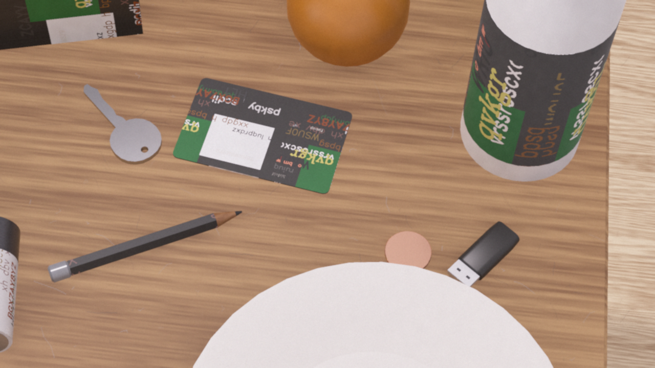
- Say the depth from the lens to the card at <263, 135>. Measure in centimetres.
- around 75.2 centimeters
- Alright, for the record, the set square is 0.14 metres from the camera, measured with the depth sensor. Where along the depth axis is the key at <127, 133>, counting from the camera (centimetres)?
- around 74.8 centimeters
